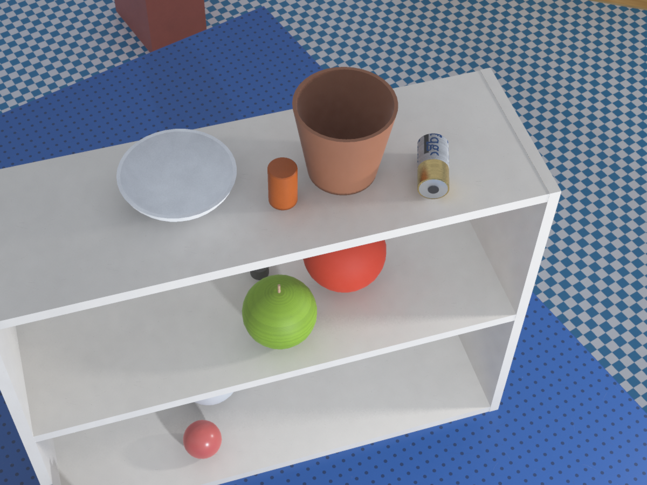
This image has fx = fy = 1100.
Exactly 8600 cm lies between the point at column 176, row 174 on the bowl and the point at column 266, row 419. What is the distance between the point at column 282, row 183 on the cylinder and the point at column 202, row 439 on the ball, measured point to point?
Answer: about 36.3 cm
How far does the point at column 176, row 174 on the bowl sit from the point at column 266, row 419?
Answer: It looks closer to 36.5 cm, so I'd double-check that 8600 cm.
